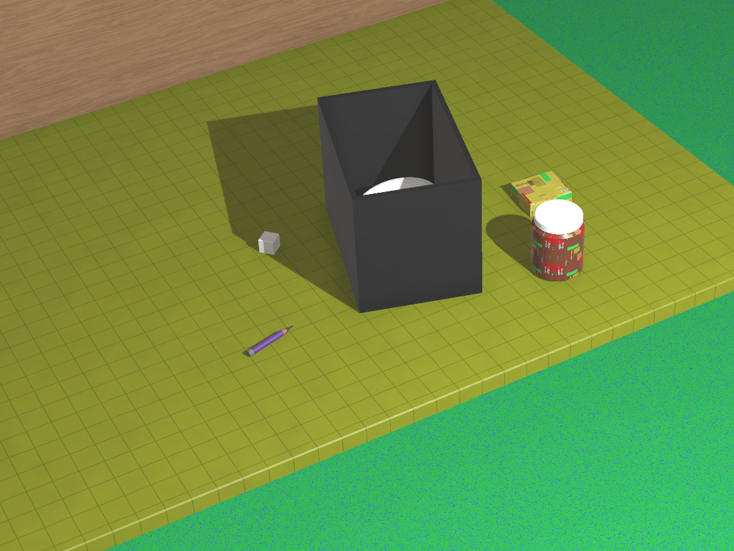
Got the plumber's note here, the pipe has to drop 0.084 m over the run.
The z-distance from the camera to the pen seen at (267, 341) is 2.5 m.
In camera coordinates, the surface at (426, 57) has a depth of 3.1 m.
